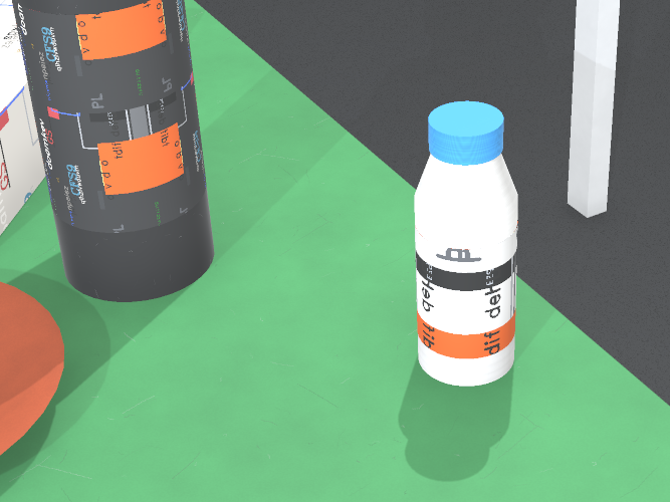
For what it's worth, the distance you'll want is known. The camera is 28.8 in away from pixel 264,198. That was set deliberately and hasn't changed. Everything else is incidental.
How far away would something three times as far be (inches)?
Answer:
Going by the figure you gave, it's 86.4 in.
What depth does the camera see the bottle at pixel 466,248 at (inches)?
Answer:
The camera is 21.7 in from the bottle at pixel 466,248.
